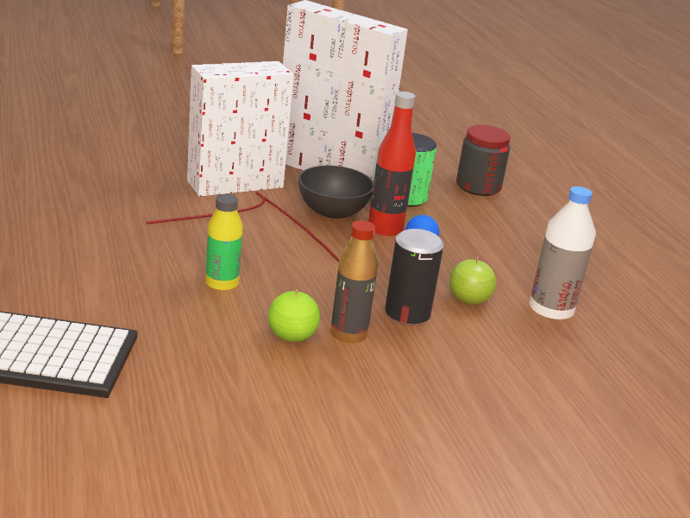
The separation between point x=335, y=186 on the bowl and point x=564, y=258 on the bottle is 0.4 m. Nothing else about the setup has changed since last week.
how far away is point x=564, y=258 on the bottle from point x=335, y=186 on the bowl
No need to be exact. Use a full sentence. Taking depth into account, point x=335, y=186 on the bowl and point x=564, y=258 on the bottle are 0.4 m apart.
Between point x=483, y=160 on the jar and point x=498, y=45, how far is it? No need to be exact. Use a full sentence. A straight line from point x=483, y=160 on the jar to point x=498, y=45 would be 0.9 m long.
